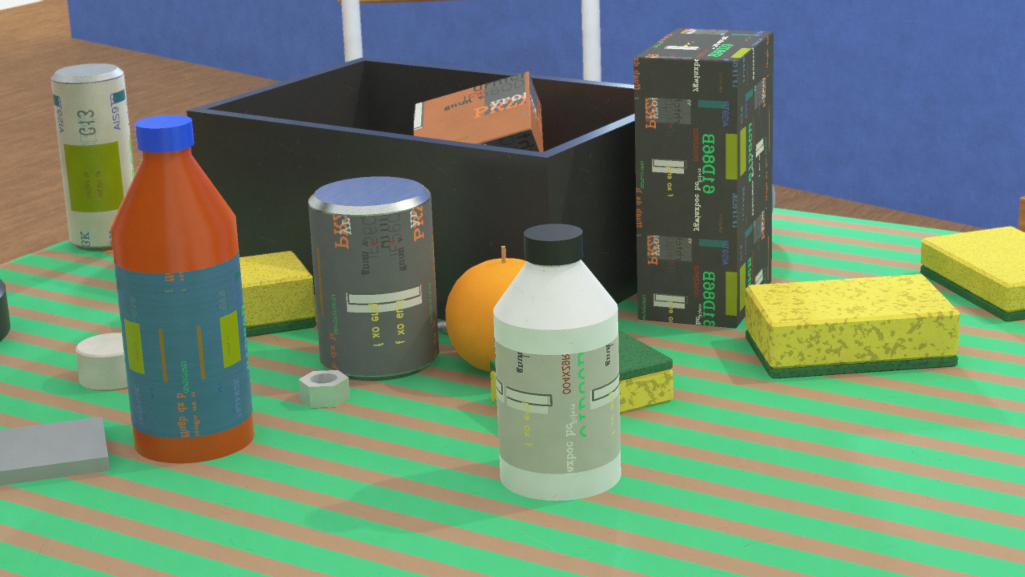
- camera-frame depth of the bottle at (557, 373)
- 93.3 cm
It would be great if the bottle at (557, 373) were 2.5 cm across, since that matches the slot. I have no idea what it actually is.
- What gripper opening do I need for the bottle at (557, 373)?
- 6.3 cm
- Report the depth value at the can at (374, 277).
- 110 cm
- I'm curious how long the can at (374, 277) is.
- 12.4 cm
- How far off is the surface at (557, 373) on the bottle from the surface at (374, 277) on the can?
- 20.3 cm
